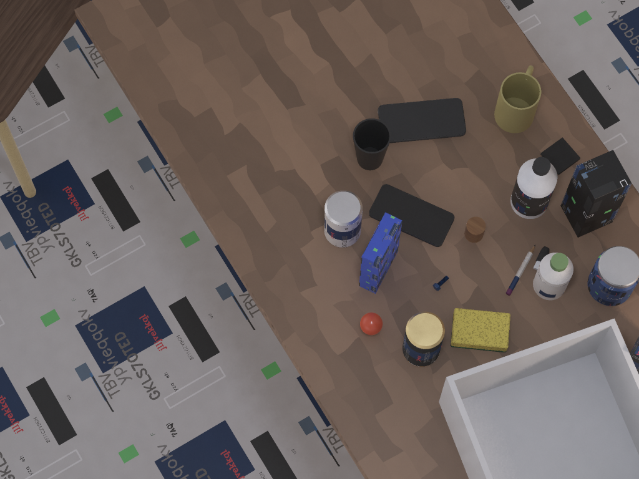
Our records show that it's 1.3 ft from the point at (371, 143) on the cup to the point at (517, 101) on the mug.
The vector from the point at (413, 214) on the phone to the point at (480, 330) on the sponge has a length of 1.1 ft.
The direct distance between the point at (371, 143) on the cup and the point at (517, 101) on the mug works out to 1.3 ft.
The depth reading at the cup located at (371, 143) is 13.8 ft.
